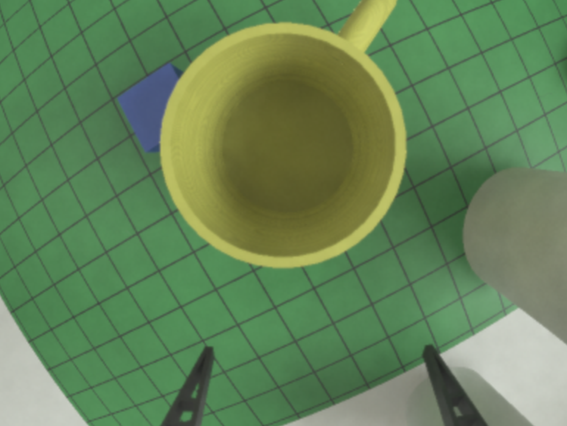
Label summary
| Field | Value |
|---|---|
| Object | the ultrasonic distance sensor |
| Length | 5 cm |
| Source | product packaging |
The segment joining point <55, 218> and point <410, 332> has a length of 20.6 cm.
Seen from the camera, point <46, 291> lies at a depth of 19.8 cm.
